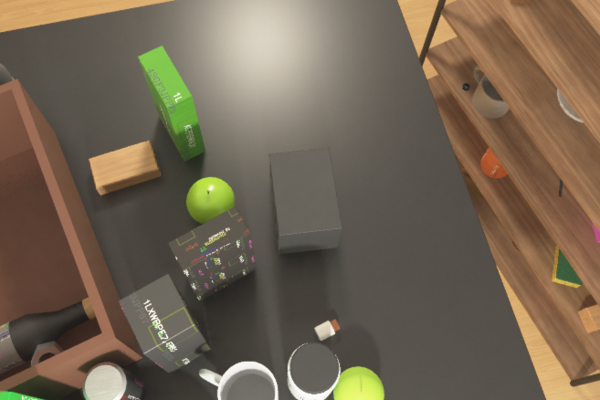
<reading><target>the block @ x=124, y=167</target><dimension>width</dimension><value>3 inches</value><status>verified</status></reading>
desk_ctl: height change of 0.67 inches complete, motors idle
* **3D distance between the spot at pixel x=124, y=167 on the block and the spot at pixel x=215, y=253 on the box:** 14 inches.
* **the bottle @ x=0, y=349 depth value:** 45 inches.
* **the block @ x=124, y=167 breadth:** 3 inches.
